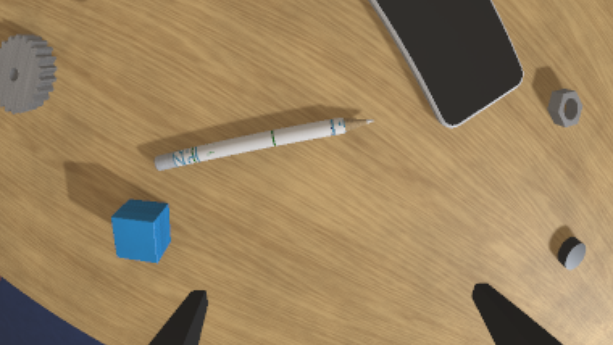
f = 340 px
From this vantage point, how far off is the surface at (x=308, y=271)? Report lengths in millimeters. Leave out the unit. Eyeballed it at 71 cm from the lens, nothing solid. 240
